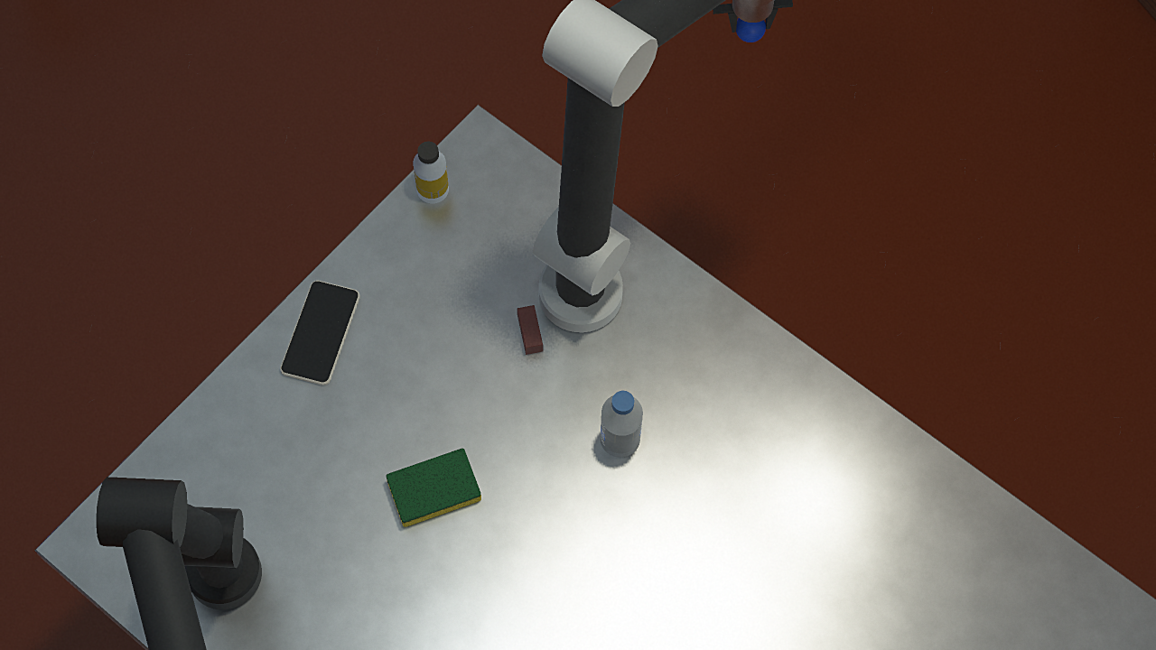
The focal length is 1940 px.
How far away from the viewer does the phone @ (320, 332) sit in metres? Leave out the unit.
2.78
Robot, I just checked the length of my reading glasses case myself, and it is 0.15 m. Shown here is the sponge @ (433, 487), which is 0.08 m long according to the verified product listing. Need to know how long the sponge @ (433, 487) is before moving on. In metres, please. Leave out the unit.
0.08
